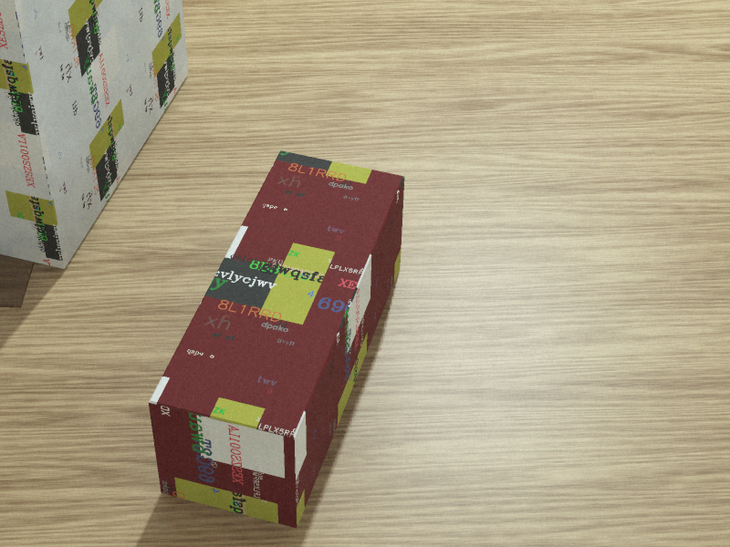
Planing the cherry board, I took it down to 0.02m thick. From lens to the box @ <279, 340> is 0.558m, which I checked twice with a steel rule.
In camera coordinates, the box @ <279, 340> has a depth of 0.558m.
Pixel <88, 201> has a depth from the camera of 0.674m.
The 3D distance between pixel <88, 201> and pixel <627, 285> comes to 0.256m.
